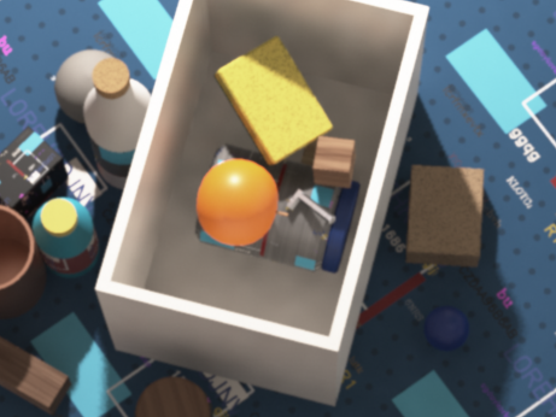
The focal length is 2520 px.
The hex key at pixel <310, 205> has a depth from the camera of 2.13 meters.
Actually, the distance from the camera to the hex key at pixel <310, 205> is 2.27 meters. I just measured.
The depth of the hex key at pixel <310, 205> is 2.27 meters.
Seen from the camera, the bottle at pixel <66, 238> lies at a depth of 2.29 meters.
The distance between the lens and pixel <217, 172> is 2.23 meters.
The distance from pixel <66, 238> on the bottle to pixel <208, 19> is 0.25 meters.
